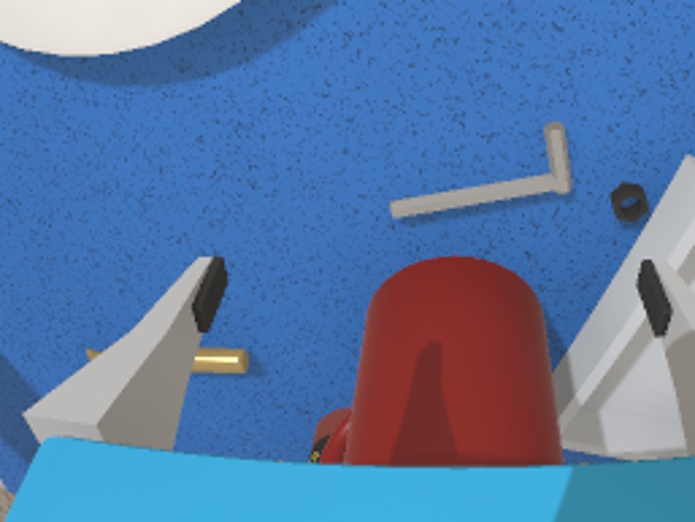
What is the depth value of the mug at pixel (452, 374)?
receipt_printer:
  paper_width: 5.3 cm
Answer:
20.6 cm, roughly.
